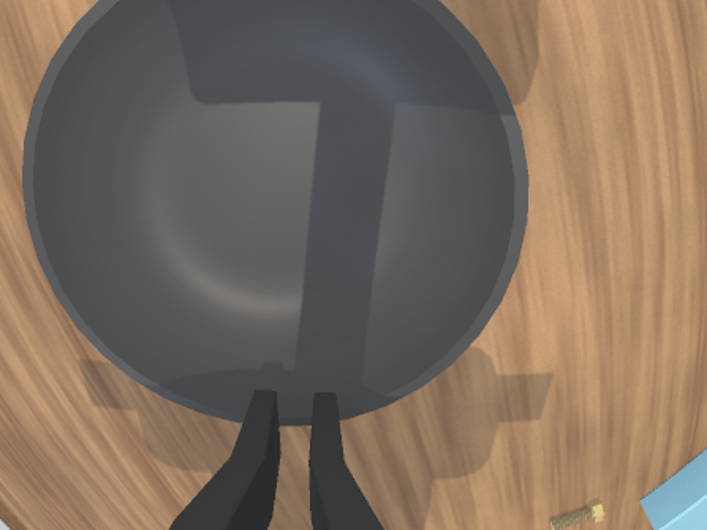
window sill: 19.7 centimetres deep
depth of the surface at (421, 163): 11.5 centimetres
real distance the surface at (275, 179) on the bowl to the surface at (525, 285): 7.2 centimetres
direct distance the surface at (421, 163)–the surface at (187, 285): 6.6 centimetres
